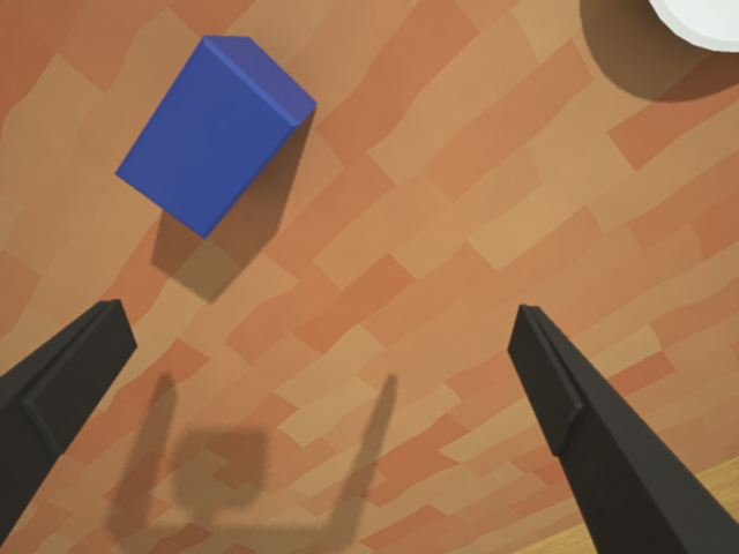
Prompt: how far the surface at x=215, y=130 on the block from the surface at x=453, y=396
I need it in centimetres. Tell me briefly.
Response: They're about 18.5cm apart.

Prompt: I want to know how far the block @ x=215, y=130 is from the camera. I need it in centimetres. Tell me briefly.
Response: Roughly 11.5cm.

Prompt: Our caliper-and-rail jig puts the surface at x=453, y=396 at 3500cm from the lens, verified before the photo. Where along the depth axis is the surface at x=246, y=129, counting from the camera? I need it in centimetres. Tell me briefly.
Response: I'd say 11.4cm.

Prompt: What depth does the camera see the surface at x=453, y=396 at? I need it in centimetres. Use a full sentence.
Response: Roughly 23.3cm. The 3500cm figure must have the wrong number or unit.

